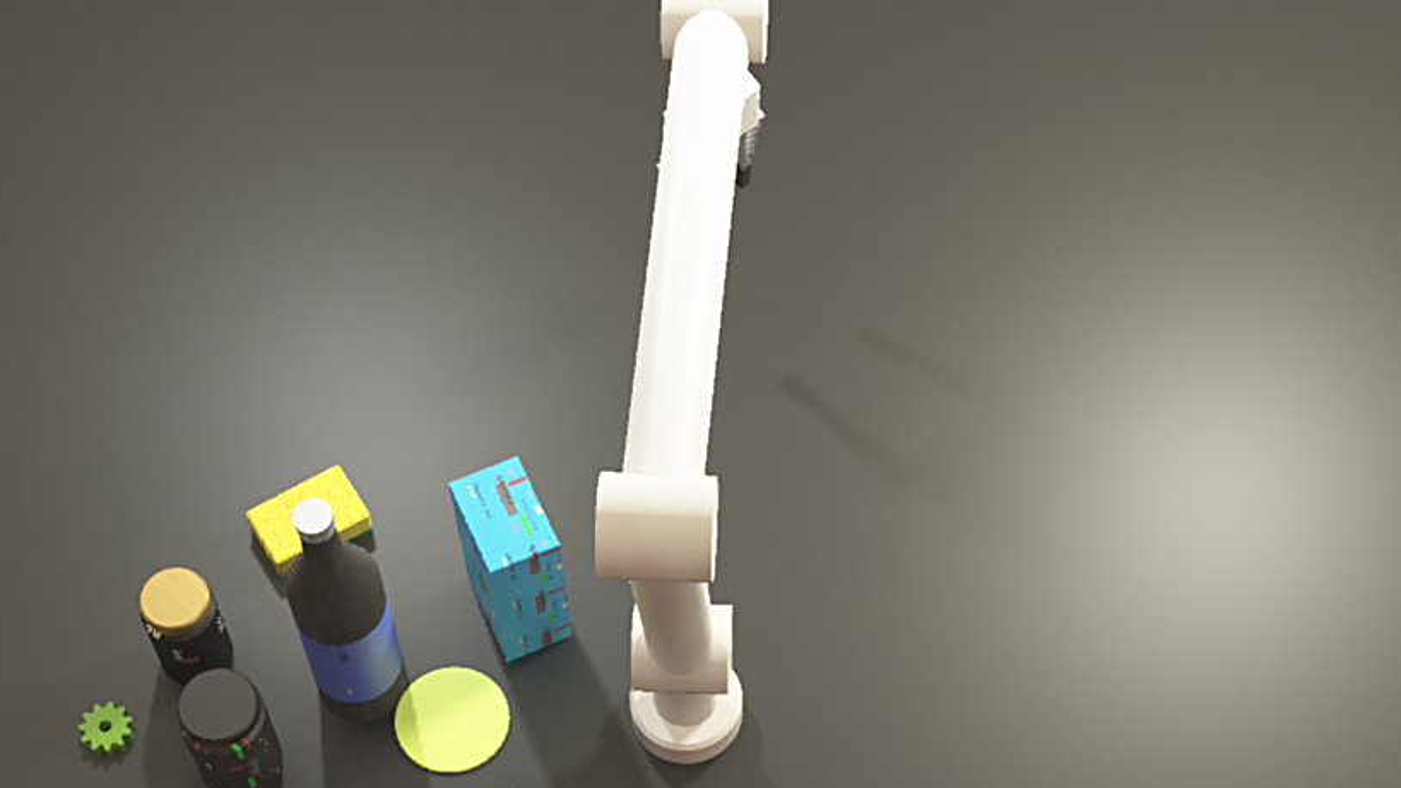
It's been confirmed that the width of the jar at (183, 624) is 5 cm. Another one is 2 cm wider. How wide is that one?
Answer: That would be 7 cm.
